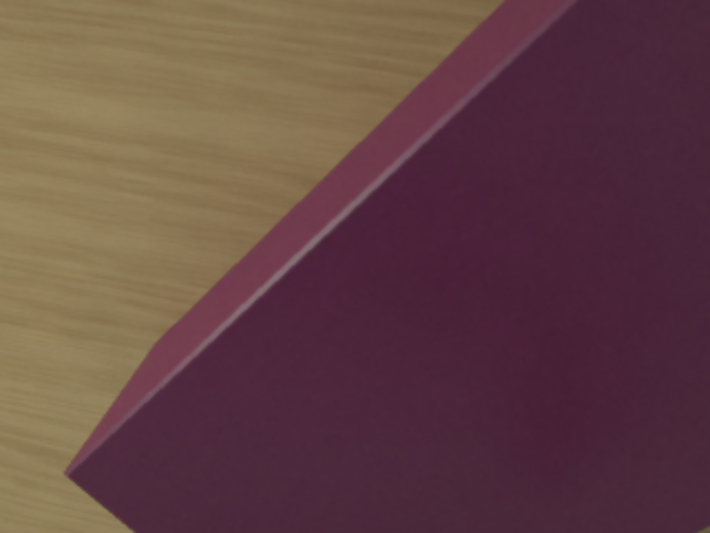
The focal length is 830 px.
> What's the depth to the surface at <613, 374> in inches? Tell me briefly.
Roughly 5.1 inches from the viewpoint.
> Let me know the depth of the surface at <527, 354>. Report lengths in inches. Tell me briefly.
It's 5.1 inches away.
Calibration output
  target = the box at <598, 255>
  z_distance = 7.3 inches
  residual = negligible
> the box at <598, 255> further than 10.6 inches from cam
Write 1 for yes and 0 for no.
0
